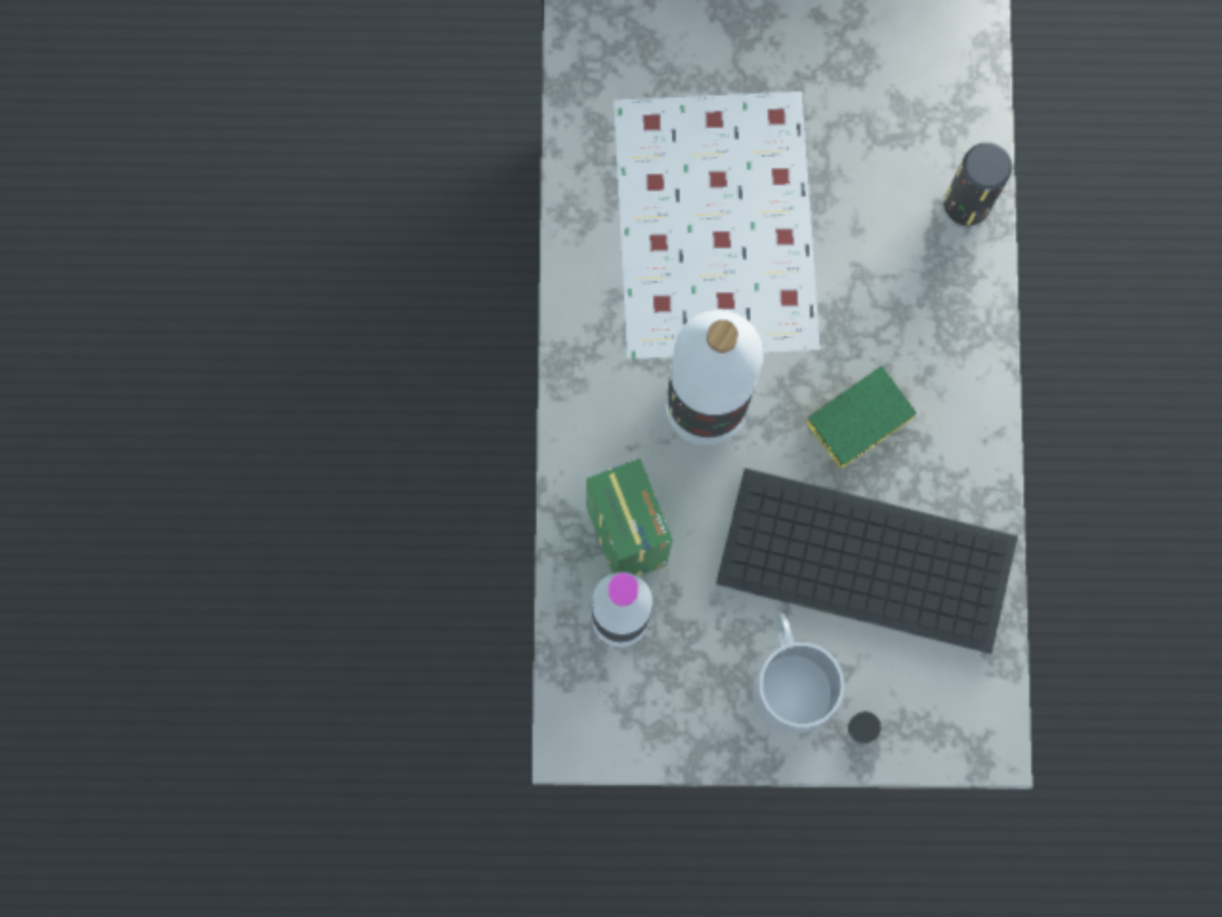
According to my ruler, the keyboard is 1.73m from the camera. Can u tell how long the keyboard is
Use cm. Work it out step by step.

Depth ≈ 173.0 cm (as stated)
Edge pixels: (729, 526), (1004, 594)
Apparent size = √((1004 − 729)² + (594 − 526)²) = 283 px
Focal length ≈ 2200 px
True size = depth × apparent size / focal length = 173.0 × 283 / 2200 = 22.3 cm
